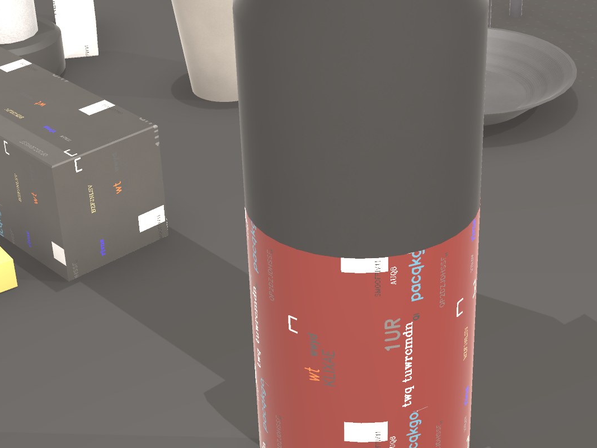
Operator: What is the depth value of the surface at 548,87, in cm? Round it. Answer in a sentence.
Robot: Seen from the camera, the surface at 548,87 lies at a depth of 89 cm.
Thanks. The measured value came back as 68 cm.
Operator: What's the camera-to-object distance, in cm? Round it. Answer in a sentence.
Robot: The range from the camera to the surface at 548,87 is 68 cm.
